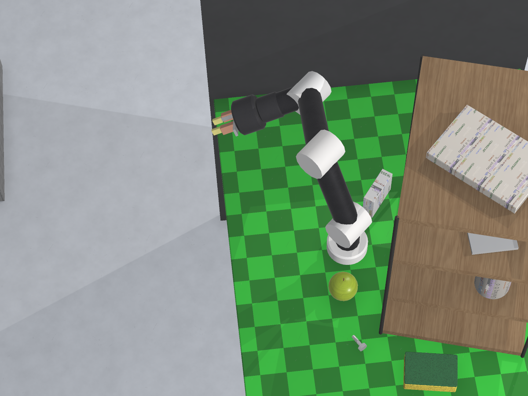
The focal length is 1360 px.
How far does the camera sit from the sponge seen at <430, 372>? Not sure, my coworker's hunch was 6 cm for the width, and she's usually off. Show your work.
True span ≈ 8.1 cm
Edges: (429, 390), (431, 353)
Apparent span = √((431 − 429)² + (390 − 353)²) = 37 px
Depth = focal length × true span / apparent span = 1360 × 8.1 / 37 = 297.7 cm
